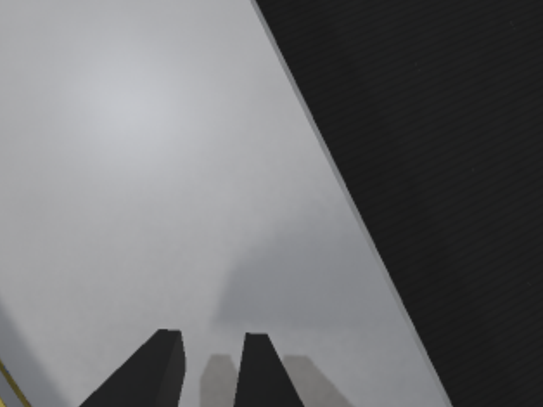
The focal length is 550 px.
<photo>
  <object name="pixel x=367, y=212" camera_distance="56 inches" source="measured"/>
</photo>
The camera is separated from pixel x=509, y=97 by 56.2 inches.
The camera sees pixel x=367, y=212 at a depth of 56 inches.
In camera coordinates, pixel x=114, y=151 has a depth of 9.1 inches.
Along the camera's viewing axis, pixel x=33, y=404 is 8.6 inches out.
